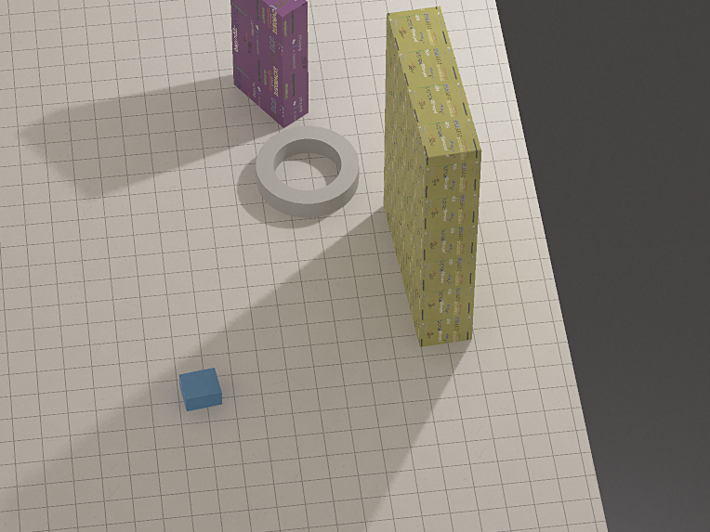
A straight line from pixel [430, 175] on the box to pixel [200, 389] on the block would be 0.4 m long.
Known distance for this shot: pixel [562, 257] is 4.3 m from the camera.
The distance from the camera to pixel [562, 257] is 4.3 m.
